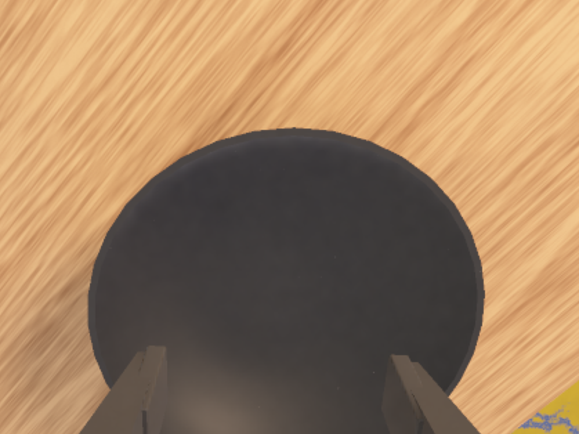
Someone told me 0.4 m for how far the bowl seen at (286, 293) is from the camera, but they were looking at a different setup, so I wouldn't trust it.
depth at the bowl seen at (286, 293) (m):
0.244
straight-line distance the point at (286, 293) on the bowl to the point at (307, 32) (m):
0.121
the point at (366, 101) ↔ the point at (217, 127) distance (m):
0.067
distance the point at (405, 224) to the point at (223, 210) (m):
0.082
